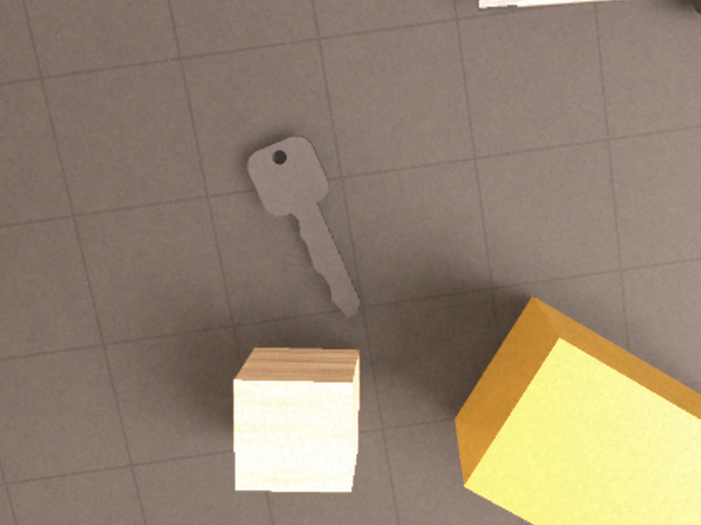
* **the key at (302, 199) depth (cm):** 24
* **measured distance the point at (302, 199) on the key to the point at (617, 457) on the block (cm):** 10.9
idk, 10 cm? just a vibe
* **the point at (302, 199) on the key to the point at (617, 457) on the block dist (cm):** 10.9
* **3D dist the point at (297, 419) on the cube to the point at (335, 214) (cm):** 5.9
